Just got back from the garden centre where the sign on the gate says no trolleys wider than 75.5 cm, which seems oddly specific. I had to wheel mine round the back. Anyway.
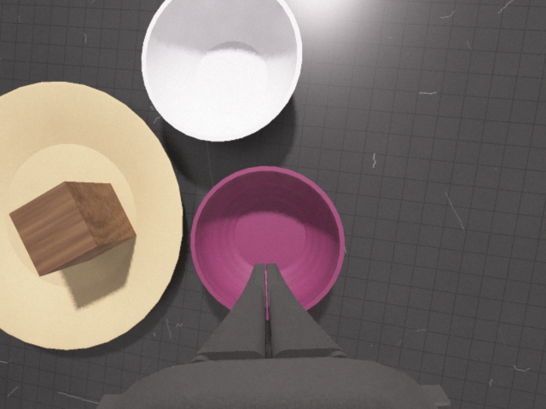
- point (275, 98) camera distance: 21.4 cm
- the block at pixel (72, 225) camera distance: 19 cm
